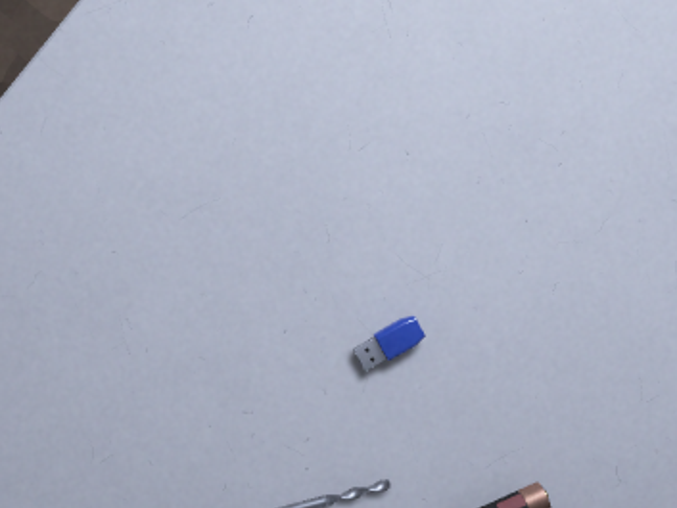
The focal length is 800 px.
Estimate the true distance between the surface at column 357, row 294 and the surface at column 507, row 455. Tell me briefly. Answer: Somewhere around 11.1 centimeters.
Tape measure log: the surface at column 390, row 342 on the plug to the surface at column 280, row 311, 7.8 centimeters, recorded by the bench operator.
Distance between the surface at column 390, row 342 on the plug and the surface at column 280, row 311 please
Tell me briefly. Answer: Based on your figure, 7.8 centimeters.
